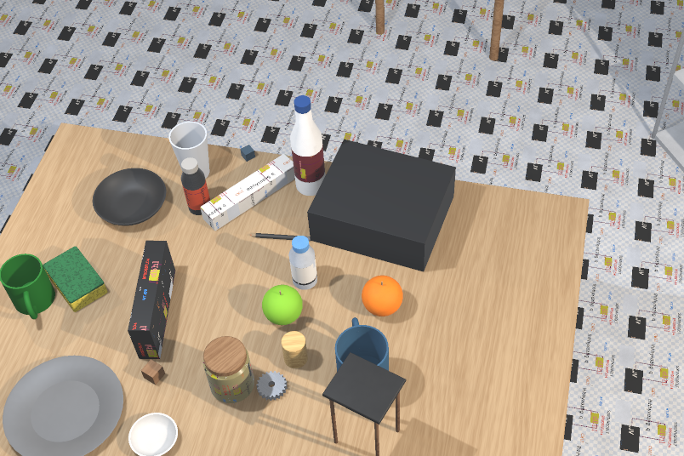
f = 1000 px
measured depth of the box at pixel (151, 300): 173 cm
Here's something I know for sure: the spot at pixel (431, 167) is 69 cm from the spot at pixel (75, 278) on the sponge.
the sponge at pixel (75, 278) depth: 184 cm
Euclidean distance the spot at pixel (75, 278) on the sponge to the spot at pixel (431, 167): 69 cm
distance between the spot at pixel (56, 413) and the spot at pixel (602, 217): 164 cm
